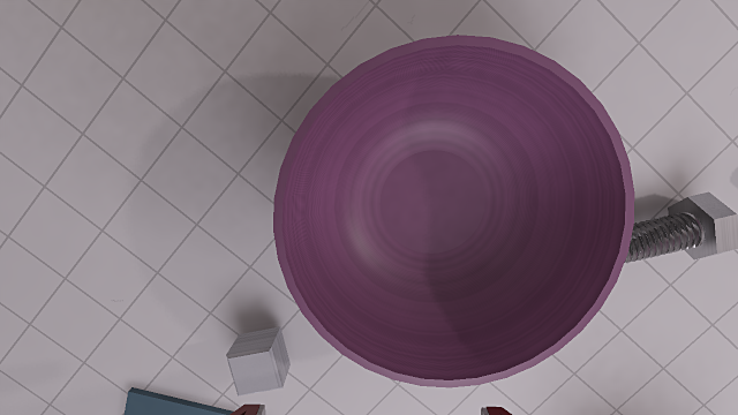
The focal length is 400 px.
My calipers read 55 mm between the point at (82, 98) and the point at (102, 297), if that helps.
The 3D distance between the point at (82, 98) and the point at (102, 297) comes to 55 mm.
